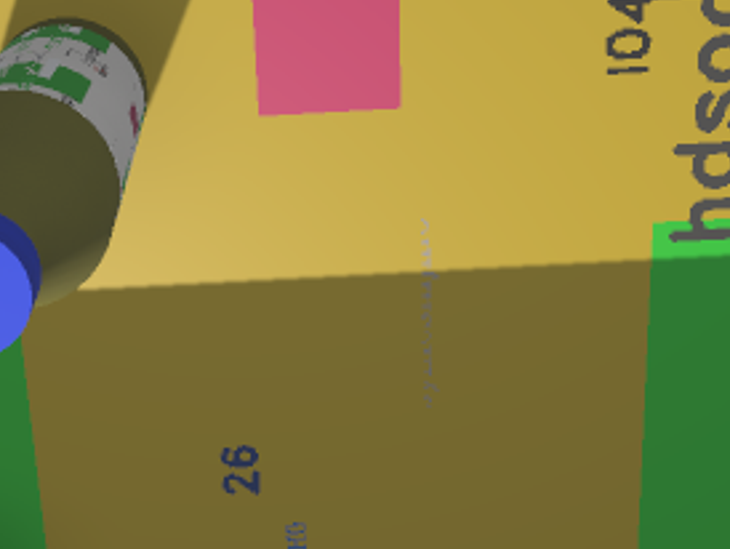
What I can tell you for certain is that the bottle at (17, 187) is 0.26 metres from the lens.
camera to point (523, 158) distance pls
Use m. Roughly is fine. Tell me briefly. 0.42 metres from the camera.
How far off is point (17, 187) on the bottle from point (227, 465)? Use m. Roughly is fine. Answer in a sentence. It comes to 0.22 metres.
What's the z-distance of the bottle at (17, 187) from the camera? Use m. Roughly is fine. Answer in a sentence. That's given as 0.26 metres.
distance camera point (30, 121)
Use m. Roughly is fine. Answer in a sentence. It's 0.28 metres away.
